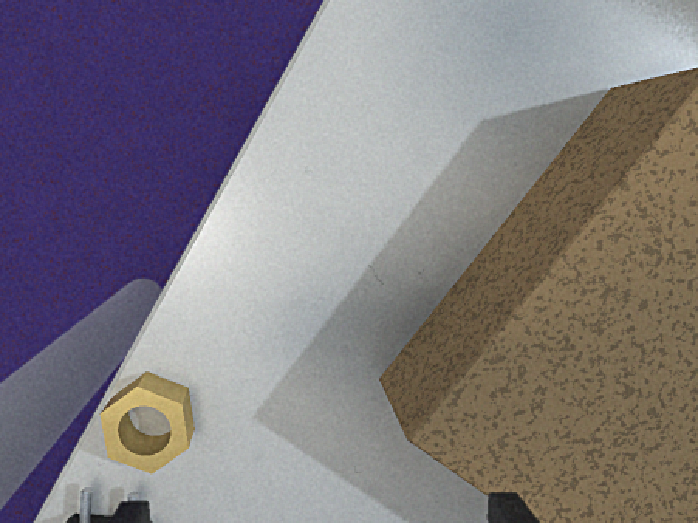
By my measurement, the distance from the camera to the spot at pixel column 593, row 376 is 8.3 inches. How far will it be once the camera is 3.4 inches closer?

4.9 inches.

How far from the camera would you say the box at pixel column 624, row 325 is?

About 8.2 inches.

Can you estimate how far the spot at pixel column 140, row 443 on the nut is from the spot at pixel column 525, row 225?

About 7.6 inches.

